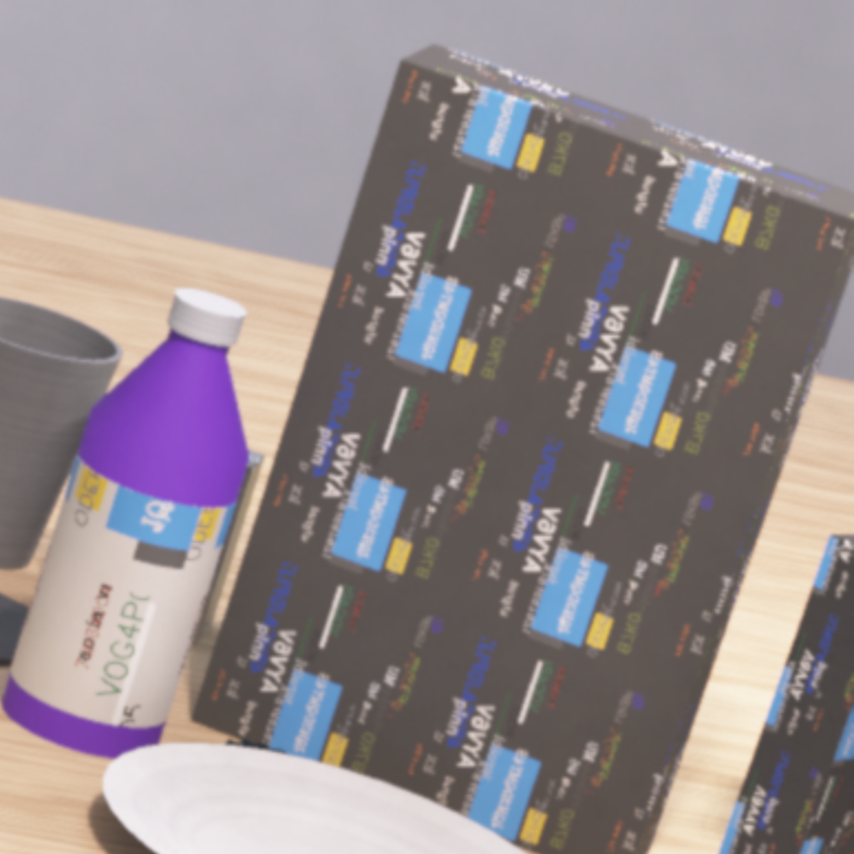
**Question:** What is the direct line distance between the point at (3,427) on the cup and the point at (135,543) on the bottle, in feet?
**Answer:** 0.7 feet

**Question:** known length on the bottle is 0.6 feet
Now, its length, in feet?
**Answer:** 0.6 feet

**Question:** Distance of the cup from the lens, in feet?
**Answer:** 7.1 feet

